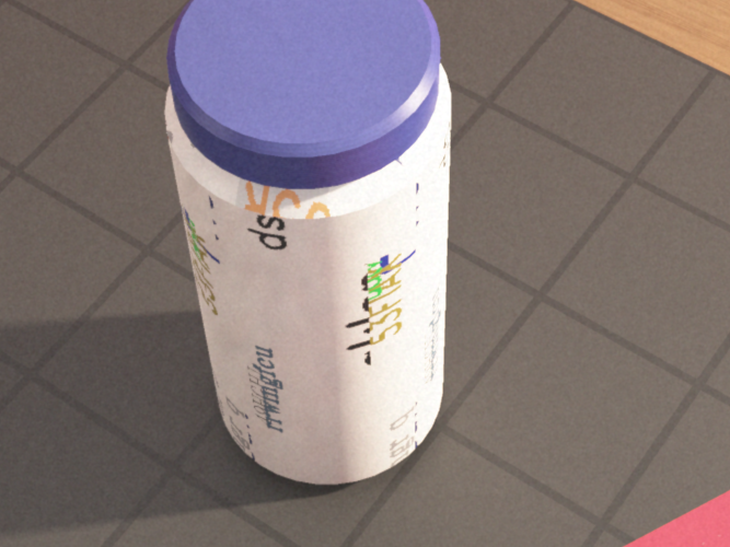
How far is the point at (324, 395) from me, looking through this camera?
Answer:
42.2 cm
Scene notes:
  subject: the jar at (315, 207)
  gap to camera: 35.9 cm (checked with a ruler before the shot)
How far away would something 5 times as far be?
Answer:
179.5 cm
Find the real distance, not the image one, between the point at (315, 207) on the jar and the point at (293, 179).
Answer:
1 cm
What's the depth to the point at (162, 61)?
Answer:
55.8 cm
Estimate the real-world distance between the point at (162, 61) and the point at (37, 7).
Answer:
5.1 cm
